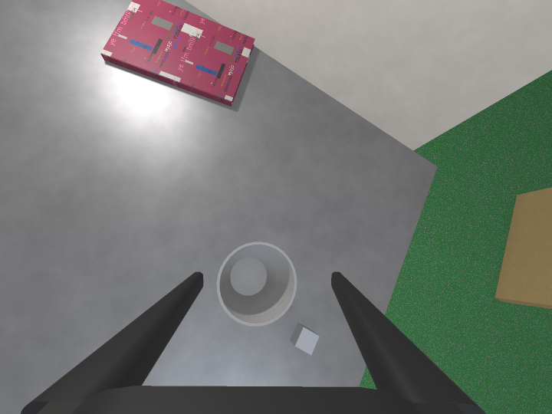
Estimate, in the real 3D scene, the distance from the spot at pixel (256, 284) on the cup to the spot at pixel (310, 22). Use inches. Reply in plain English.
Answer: approx 21.3 in
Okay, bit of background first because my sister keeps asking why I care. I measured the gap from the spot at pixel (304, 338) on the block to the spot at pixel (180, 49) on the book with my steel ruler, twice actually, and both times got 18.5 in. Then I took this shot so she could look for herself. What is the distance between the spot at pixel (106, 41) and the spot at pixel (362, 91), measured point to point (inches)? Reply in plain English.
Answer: 19.2 in
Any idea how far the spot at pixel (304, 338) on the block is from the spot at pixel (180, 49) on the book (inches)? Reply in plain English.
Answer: No need to estimate: it's 18.5 in.
